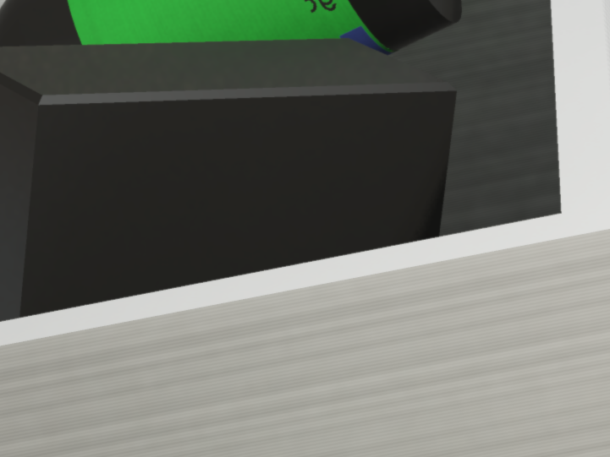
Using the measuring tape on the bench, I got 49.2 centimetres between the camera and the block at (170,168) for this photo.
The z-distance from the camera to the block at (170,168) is 49.2 centimetres.
